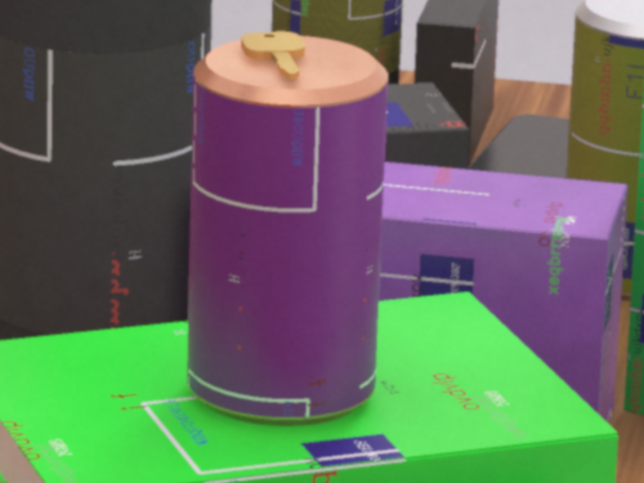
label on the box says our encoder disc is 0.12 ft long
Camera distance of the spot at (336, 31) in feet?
Approximately 6.3 ft.
